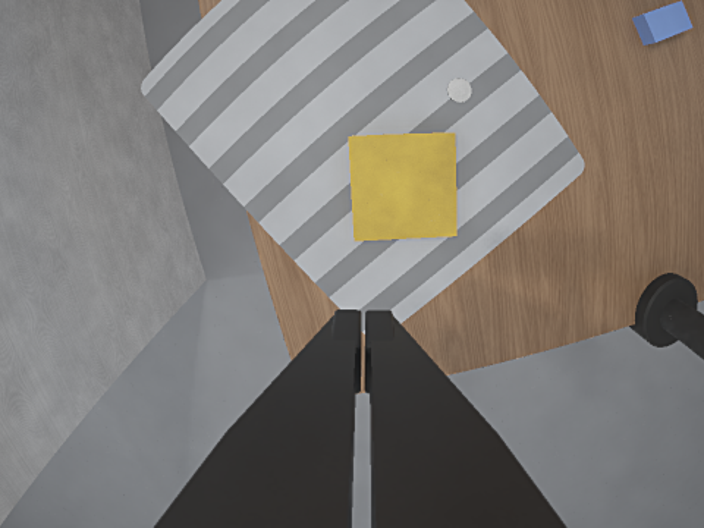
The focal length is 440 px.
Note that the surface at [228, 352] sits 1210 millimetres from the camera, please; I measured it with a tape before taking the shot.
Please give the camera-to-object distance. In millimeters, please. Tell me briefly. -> 1210 millimetres.
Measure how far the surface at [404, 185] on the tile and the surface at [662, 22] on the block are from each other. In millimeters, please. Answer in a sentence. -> It comes to 330 millimetres.
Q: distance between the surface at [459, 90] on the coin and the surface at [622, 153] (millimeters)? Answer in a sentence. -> I get 189 millimetres.
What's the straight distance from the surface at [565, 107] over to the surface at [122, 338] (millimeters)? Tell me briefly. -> Straight line: 754 millimetres.
